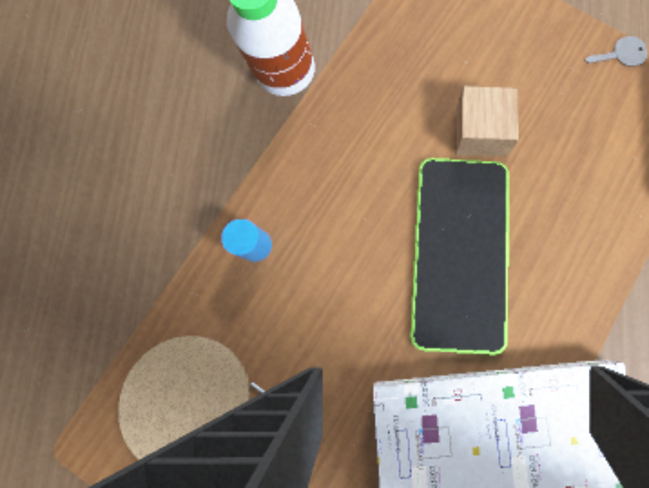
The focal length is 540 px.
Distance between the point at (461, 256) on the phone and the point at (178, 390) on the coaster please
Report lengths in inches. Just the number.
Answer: 9
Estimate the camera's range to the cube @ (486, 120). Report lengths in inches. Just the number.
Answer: 15
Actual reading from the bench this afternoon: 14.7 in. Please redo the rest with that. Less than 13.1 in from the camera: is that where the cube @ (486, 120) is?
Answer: no
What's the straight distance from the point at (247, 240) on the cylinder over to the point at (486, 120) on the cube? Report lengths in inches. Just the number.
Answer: 7.5
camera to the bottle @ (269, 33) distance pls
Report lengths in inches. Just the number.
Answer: 14.1
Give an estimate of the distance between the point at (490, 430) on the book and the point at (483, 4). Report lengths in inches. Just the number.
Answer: 13.3
